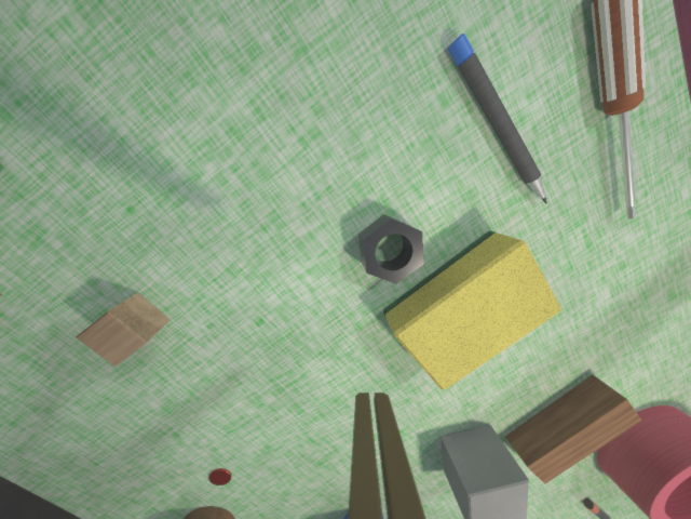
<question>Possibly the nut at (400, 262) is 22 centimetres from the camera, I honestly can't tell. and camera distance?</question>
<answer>Somewhere near 17.8 centimetres.</answer>
